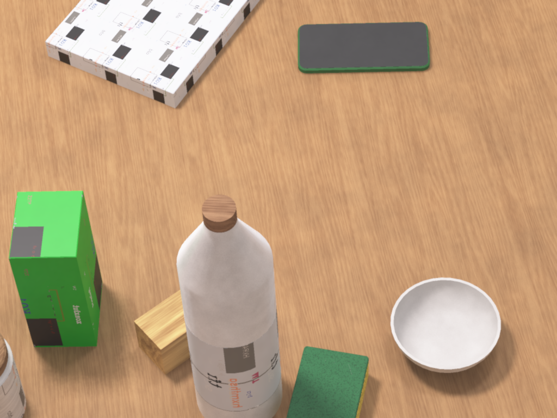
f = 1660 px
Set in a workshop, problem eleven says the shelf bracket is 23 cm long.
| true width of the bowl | 11 cm. |
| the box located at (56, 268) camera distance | 163 cm. |
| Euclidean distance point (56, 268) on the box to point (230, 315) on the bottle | 22 cm. |
